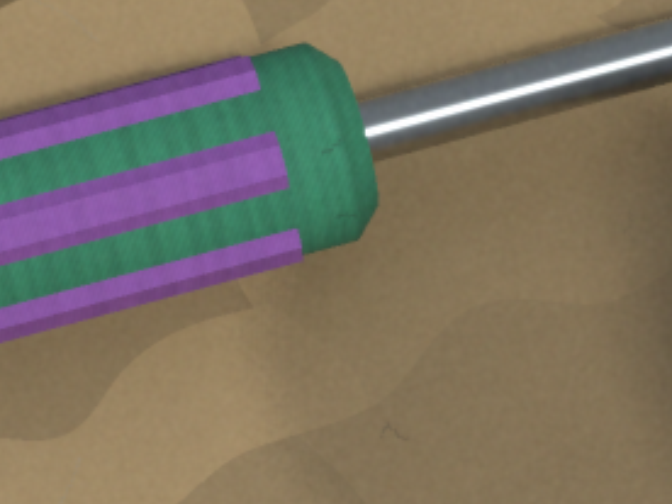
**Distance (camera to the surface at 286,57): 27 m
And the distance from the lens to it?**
About 27 inches, going by the photo. Is 27 m a typo?

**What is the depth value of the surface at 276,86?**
26 inches

